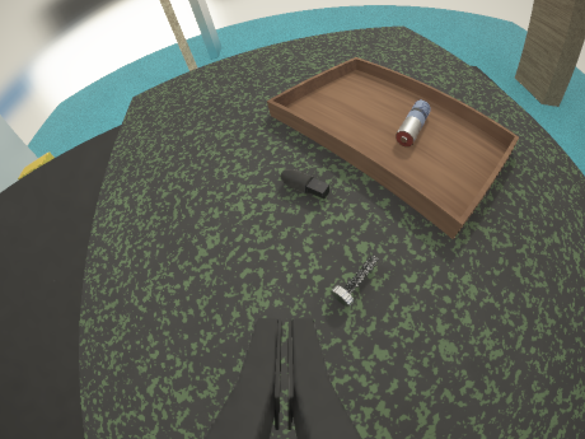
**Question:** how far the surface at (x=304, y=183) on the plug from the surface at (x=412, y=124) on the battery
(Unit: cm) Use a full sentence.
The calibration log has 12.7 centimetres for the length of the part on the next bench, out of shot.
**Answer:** From the surface at (x=304, y=183) on the plug to the surface at (x=412, y=124) on the battery it is 9.2 centimetres.

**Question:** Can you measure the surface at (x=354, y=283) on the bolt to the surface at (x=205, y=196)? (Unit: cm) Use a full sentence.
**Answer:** From the surface at (x=354, y=283) on the bolt to the surface at (x=205, y=196) it is 12 centimetres.

